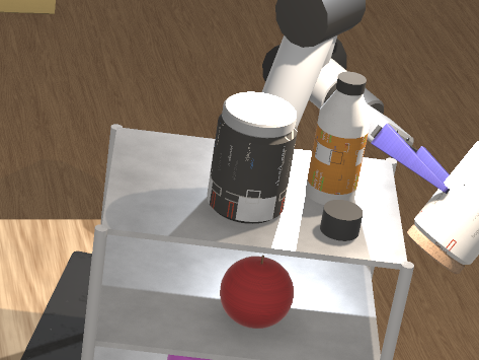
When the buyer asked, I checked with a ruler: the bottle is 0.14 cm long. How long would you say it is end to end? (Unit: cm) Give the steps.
0.14 cm can't be right, so I'll go by the picture.
Depth ≈ 168.2 cm
Opposite edges: (328, 201), (353, 72)
Span in pixels = √((353 - 328)² + (201 - 72)²) = 131 px
Focal length ≈ 1590 px
True span = depth × span in pixels / focal length = 168.2 × 131 / 1590 = 13.9 cm
